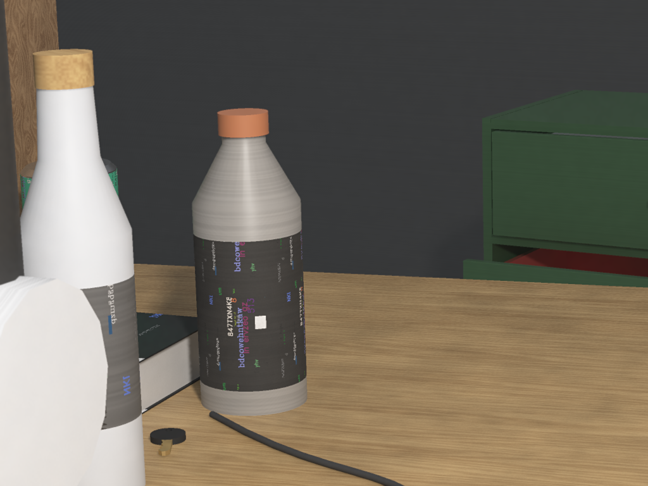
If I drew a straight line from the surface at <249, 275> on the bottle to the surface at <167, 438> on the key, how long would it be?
10.7 centimeters

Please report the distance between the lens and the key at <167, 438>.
102.1 centimeters

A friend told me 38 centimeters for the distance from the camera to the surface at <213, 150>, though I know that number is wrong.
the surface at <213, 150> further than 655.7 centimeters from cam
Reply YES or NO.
NO

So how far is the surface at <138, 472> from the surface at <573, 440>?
24.5 centimeters

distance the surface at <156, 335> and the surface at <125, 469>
20.4 centimeters

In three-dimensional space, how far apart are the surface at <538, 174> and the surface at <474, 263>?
15.5 centimeters

